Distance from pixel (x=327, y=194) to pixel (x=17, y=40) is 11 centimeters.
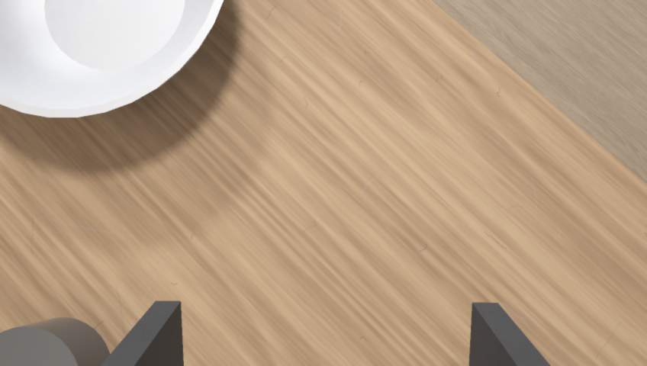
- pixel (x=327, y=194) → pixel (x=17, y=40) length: 11 centimeters
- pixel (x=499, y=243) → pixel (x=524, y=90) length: 5 centimeters
